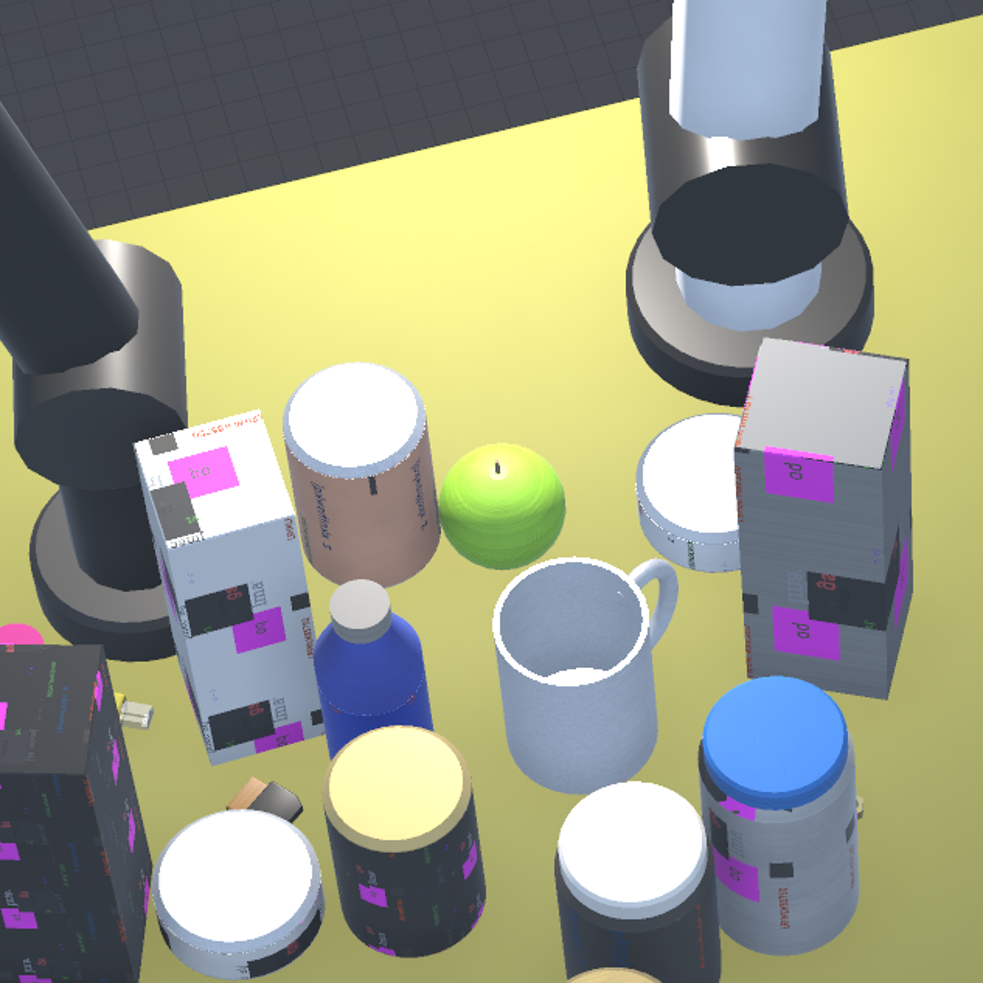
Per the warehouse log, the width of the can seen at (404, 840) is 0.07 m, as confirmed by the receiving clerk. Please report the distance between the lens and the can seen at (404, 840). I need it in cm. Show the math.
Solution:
Actual size = 7.0 cm, as given
Edge pixels: (331, 852), (477, 831)
Size in pixels = √((477 − 331)² + (852 − 831)²) = 148 px
Focal length ≈ 5770 px
Distance = focal length × actual size ÷ size in pixels = 5770 × 7.0 ÷ 148 = 272.9 cm
